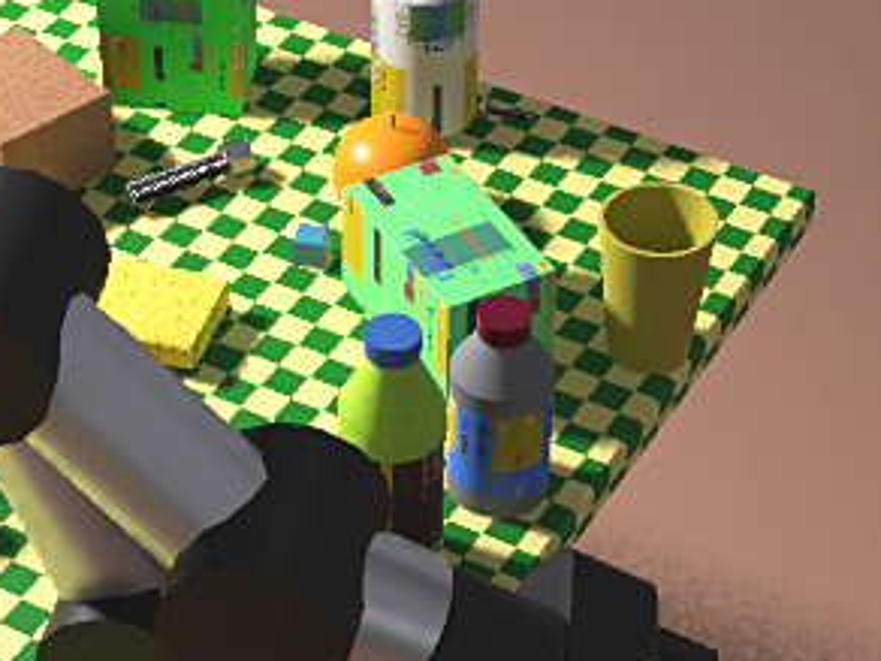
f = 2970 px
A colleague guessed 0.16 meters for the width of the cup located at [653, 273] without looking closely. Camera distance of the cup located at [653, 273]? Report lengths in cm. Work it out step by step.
Actual size ≈ 5.6 cm
Opposite edges: (604, 277), (704, 277)
Size in the image = 704 - 604 = 100 px
Depth = focal length · actual size / size in the image = 2970 · 5.6 / 100 = 166.3 cm
